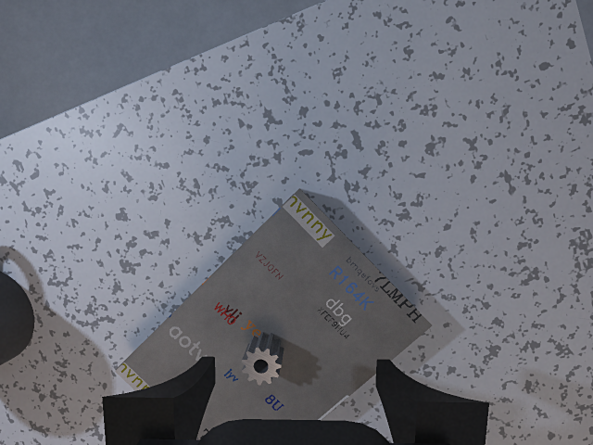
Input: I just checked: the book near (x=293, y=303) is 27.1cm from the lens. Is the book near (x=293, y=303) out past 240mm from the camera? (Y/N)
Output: Y.
